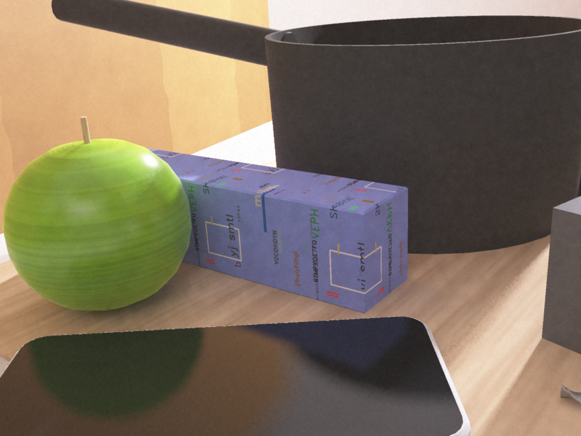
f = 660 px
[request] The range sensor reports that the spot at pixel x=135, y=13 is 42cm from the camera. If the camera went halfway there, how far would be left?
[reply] 21cm
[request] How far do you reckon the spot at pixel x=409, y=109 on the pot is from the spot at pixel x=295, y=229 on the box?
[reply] 7.4cm
